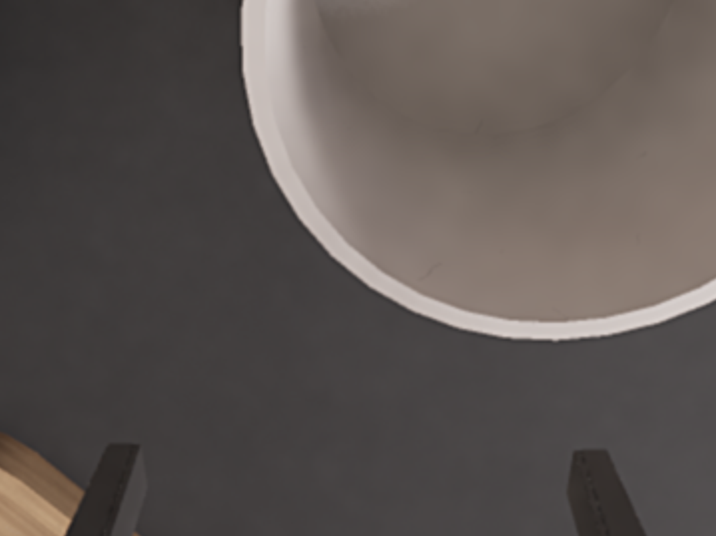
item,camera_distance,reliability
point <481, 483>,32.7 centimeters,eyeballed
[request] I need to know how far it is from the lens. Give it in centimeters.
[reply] Along the camera's viewing axis, point <481, 483> is 26.9 centimetres out.
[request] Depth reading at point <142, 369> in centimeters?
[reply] In camera coordinates, point <142, 369> has a depth of 25.1 centimetres.
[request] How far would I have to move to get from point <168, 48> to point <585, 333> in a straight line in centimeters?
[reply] Point <168, 48> and point <585, 333> are 12.5 centimetres apart.
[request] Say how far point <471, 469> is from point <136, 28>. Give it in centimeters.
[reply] A string stretched from point <471, 469> to point <136, 28> would measure 16.1 centimetres.
